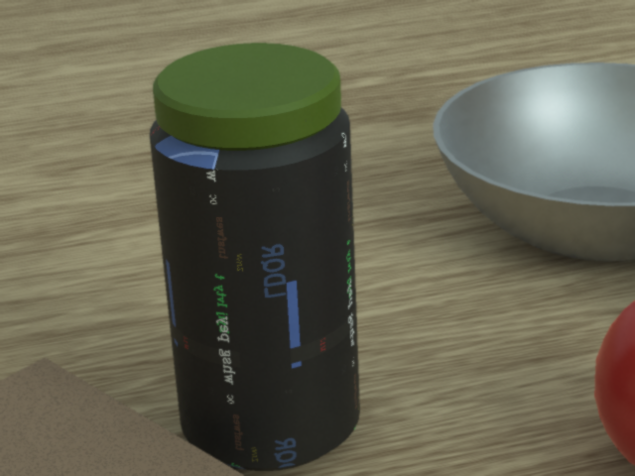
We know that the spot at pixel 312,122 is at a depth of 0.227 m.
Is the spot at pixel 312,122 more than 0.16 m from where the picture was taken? yes
